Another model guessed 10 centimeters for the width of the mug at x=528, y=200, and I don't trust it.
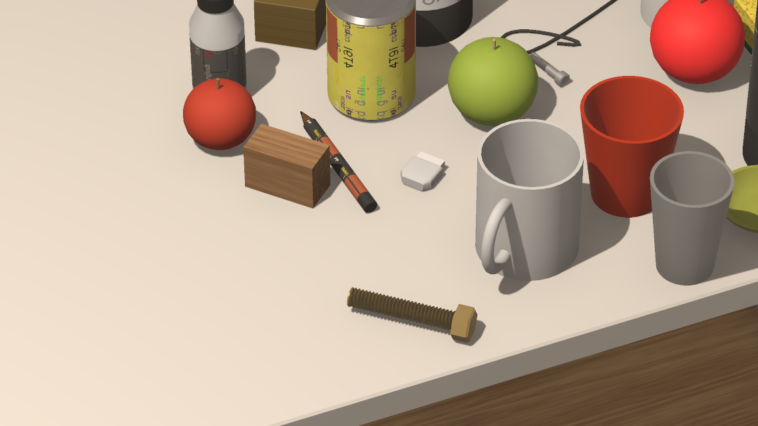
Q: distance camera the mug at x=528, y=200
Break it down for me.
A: Real size ≈ 8.1 cm
Edges: (477, 198), (581, 201)
Size in pixels = sqrt((581 - 477)^2 + (201 - 198)^2) = 104 px
Focal length ≈ 3070 px
Depth = focal length * real size / size in pixels = 3070 * 8.1 / 104 = 239.1 cm
